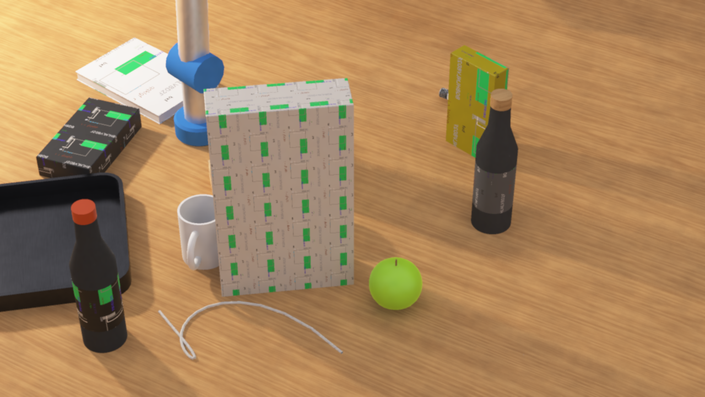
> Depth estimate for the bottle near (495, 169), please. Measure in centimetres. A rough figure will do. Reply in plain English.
Measured from the camera, the bottle near (495, 169) is 190 centimetres away.
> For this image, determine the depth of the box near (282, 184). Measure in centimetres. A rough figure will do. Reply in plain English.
Relative to the camera, the box near (282, 184) sits at a depth of 176 centimetres.
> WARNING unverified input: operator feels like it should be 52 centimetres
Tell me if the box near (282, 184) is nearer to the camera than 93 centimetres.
no
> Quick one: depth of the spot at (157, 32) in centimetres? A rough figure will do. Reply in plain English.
The spot at (157, 32) sits 240 centimetres from the camera.
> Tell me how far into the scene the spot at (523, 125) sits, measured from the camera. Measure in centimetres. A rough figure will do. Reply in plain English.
The camera depth at the spot at (523, 125) is 218 centimetres.
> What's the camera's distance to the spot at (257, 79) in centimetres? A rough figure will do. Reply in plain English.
The depth of the spot at (257, 79) is 229 centimetres.
